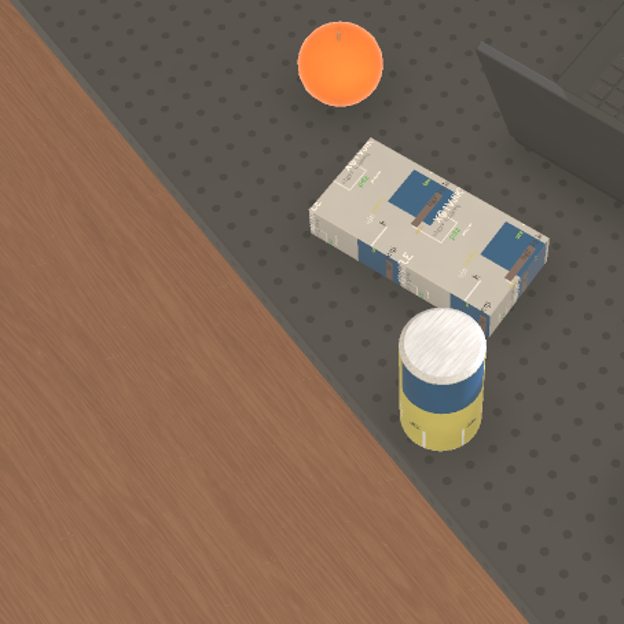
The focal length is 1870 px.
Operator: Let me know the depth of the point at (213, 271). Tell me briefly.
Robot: It's 2.48 m away.
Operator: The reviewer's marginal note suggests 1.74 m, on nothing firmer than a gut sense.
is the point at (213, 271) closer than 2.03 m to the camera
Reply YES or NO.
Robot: NO
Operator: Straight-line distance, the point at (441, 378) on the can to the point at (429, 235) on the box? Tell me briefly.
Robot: About 0.2 m.
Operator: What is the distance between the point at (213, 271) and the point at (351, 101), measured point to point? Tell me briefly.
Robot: That's roughly 0.87 m.
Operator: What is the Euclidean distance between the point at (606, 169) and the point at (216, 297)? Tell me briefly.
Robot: Looks like 1 m.
